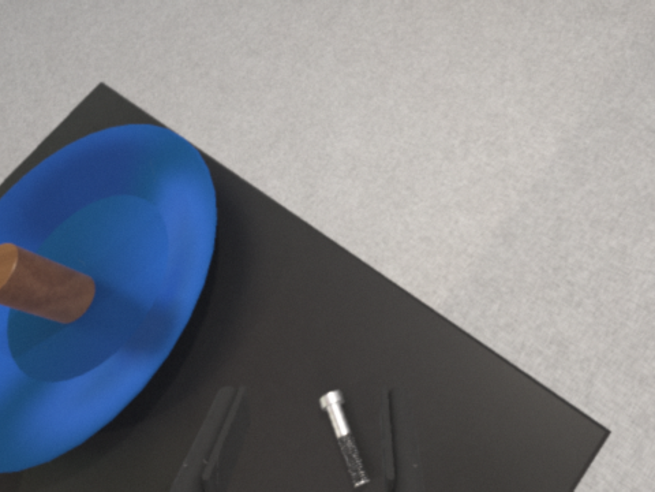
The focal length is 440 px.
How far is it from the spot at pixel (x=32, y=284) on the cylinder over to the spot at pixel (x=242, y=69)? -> That's roughly 60.6 inches.
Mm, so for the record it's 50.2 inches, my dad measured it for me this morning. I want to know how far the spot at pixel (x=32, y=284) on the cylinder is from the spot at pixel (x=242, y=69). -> Based on your figure, 50.2 inches.
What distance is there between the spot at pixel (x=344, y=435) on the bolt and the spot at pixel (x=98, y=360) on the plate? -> It comes to 6 inches.
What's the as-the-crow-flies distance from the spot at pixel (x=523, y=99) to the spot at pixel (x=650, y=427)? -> It comes to 26.8 inches.
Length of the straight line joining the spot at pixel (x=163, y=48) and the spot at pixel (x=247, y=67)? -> Straight line: 17.3 inches.
